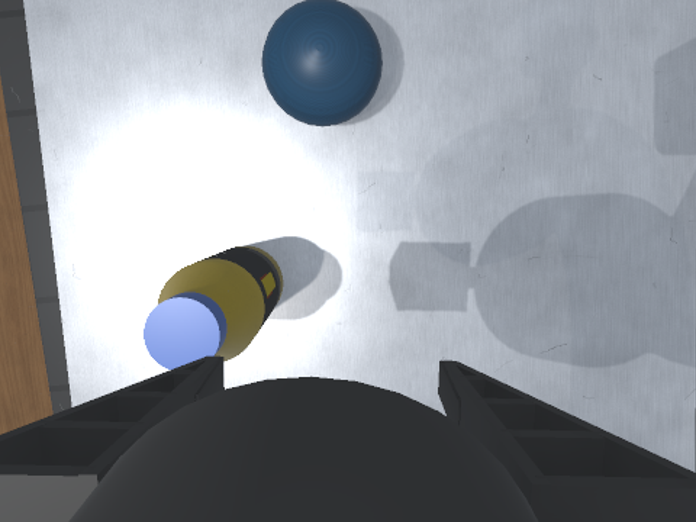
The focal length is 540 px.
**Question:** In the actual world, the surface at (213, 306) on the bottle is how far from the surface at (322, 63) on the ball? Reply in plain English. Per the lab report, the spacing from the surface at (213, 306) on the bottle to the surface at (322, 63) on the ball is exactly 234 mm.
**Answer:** Straight line: 234 mm.

